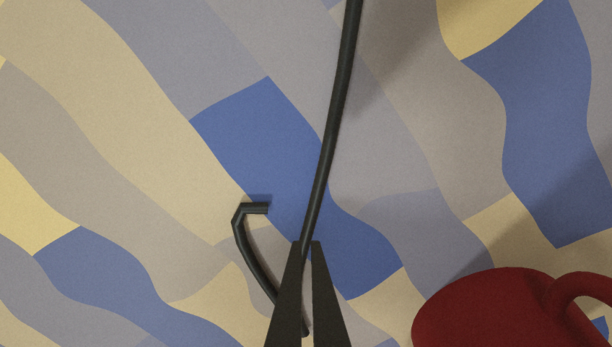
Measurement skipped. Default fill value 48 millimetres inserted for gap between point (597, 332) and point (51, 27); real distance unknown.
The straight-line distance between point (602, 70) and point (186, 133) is 162 millimetres.
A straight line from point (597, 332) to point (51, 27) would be 253 millimetres long.
